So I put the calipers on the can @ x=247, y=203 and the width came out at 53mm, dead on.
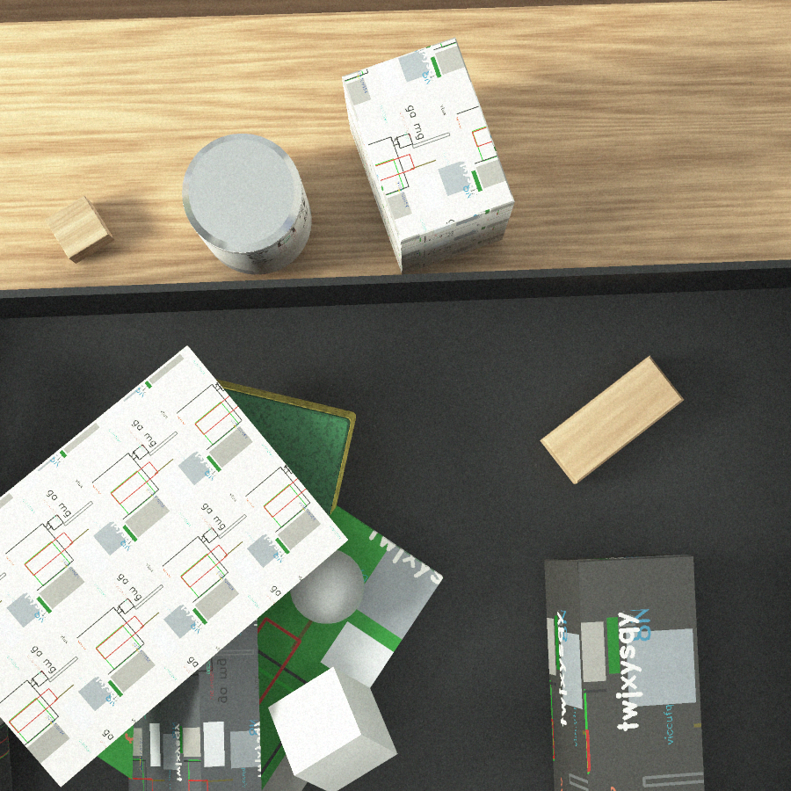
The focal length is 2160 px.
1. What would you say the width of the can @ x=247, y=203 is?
53mm
